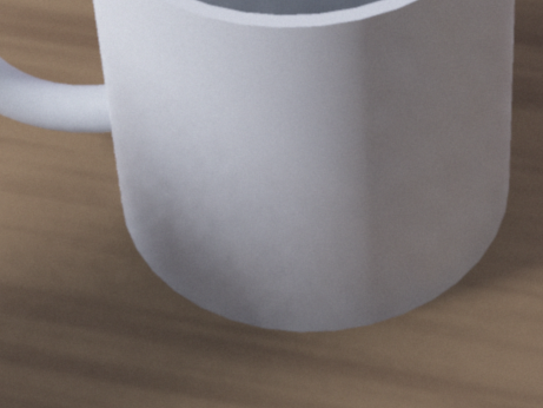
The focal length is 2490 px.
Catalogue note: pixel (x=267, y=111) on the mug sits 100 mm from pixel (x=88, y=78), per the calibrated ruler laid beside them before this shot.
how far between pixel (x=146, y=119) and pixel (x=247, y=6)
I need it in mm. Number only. 68
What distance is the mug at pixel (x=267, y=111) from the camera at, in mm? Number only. 429
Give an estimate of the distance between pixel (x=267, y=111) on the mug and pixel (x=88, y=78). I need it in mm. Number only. 100
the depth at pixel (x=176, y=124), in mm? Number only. 441
